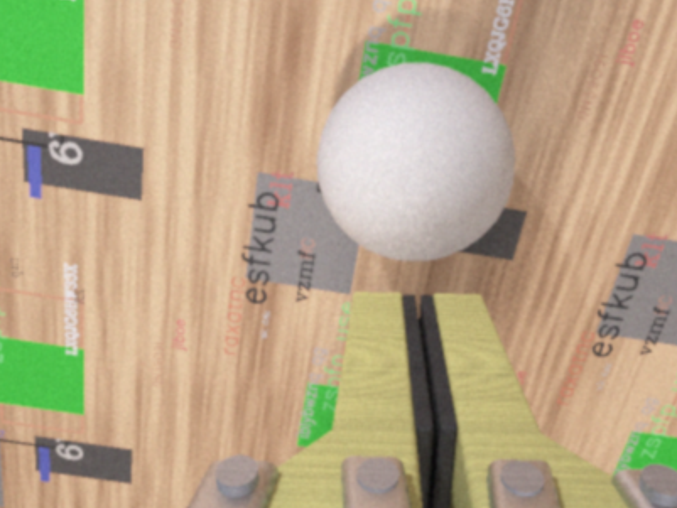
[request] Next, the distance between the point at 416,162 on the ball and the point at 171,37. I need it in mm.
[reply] 123 millimetres
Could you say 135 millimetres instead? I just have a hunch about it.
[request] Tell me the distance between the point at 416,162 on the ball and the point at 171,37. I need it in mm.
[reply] 123 millimetres
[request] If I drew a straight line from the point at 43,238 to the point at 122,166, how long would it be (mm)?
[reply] 55 millimetres
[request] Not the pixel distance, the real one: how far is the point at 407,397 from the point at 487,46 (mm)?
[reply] 207 millimetres
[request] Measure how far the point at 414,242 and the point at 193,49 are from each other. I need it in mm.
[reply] 124 millimetres
